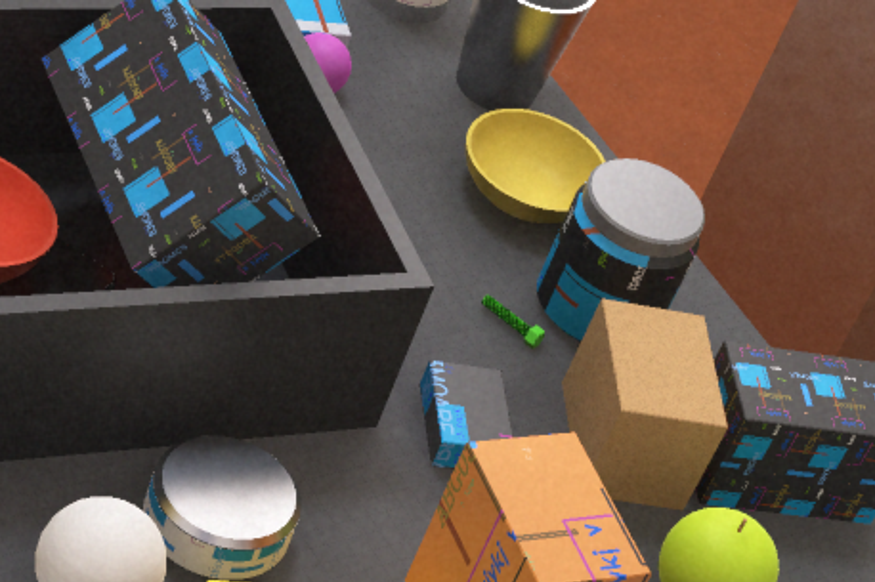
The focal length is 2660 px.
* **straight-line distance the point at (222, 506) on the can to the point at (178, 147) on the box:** 21 cm
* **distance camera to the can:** 147 cm
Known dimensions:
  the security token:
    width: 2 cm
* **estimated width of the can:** 8 cm
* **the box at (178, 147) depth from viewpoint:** 151 cm
